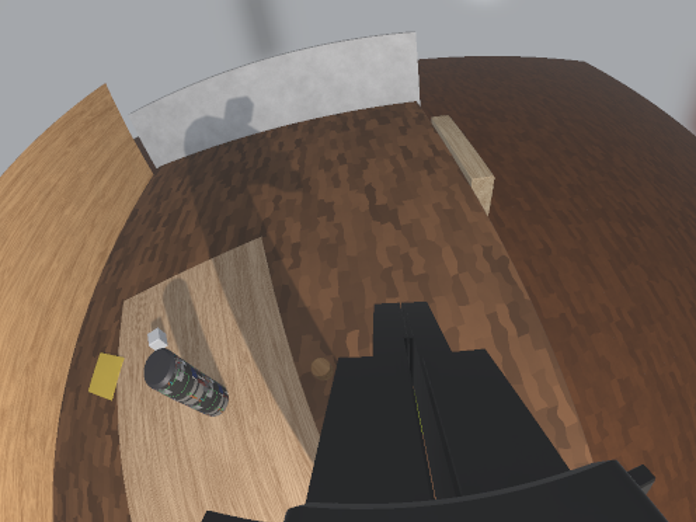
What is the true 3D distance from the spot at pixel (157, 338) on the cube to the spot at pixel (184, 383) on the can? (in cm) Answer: about 20 cm
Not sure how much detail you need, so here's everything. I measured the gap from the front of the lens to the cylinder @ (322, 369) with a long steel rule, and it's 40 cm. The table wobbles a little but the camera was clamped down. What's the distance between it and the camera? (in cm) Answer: 40 cm
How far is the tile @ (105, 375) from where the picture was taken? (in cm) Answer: about 47.3 cm
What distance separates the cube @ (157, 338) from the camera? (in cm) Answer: about 47.5 cm
